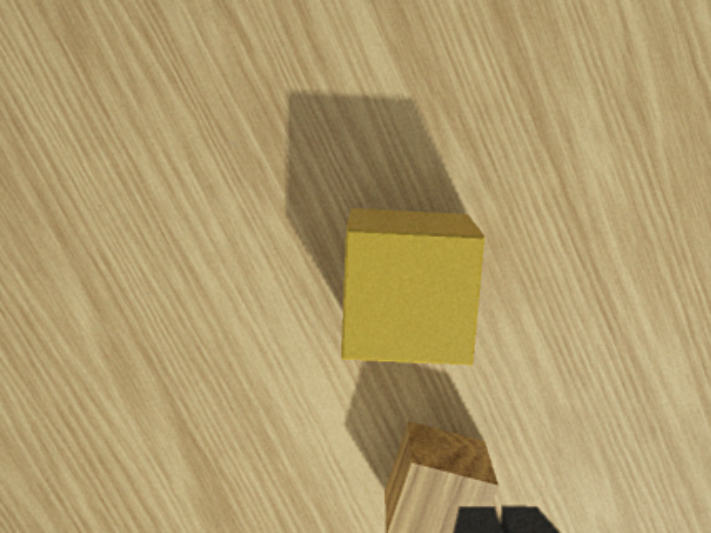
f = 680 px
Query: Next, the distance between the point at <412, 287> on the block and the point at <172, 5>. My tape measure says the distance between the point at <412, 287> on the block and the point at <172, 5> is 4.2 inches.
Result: 4.2 inches
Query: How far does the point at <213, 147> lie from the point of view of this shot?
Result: ~8.2 inches
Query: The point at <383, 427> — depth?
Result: ~9 inches
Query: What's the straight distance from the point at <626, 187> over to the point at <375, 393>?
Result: ~4.1 inches
